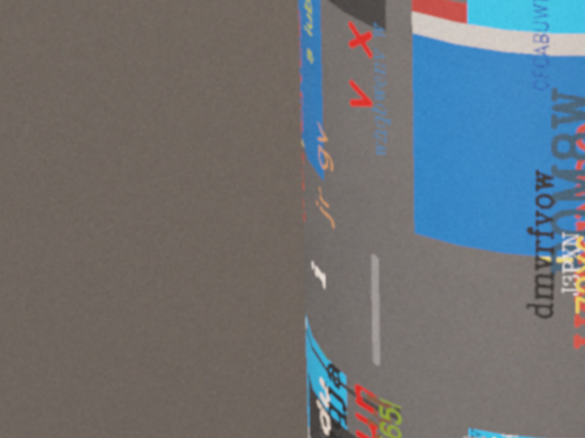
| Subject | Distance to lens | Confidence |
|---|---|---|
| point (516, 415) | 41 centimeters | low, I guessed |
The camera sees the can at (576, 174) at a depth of 56 centimeters.
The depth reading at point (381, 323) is 59 centimeters.
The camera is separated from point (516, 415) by 58 centimeters.
